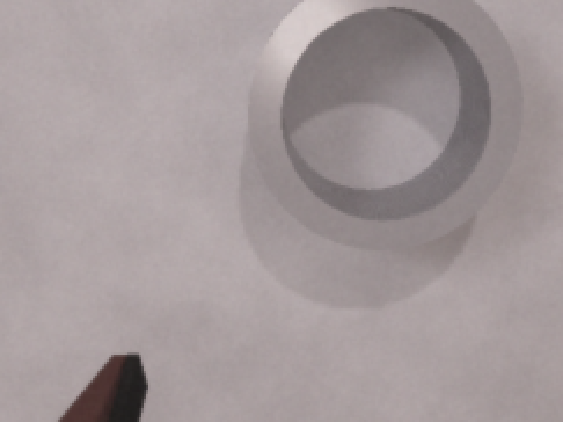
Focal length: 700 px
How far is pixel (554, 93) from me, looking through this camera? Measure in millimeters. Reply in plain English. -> It's roughly 294 millimetres from the lens.
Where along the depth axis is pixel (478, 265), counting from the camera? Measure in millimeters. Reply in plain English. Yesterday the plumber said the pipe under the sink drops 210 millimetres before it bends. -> The camera is 316 millimetres from pixel (478, 265).
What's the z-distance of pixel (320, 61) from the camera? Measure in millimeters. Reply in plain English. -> Maybe 292 millimetres.
